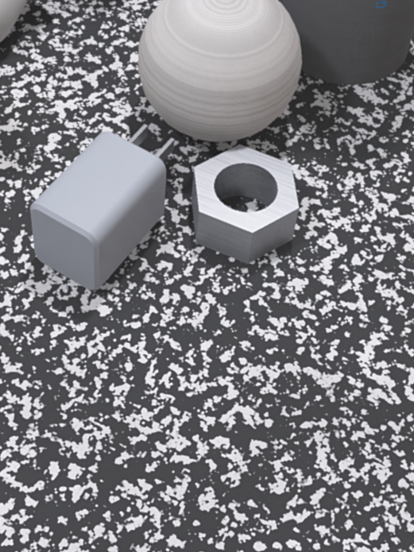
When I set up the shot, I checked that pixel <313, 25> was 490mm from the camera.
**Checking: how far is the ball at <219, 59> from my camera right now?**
About 434mm.

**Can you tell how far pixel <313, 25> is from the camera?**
490mm.

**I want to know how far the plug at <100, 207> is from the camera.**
About 416mm.

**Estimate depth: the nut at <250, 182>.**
About 462mm.

